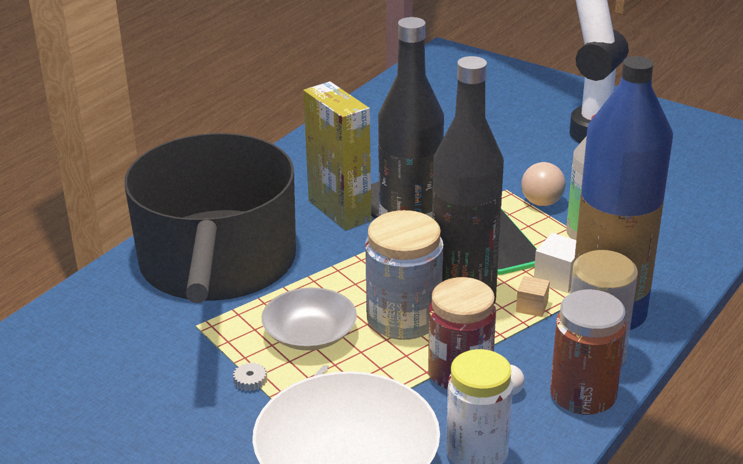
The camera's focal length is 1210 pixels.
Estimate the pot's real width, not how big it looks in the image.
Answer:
0.19 m
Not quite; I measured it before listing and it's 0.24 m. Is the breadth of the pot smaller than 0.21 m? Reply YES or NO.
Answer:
NO
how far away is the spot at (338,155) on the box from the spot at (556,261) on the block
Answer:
0.37 m
